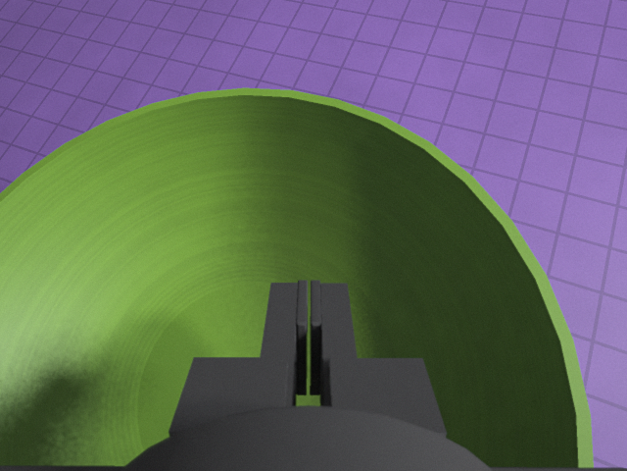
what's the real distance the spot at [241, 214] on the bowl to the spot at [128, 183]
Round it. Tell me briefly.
About 4 centimetres, straight-line.

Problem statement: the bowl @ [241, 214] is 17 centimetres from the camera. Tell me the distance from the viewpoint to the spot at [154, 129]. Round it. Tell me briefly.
15 centimetres.

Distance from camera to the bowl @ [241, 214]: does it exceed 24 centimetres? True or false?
false

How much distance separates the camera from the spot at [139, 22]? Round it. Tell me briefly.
24 centimetres from the camera.

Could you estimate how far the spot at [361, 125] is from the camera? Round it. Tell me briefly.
14 centimetres from the camera.

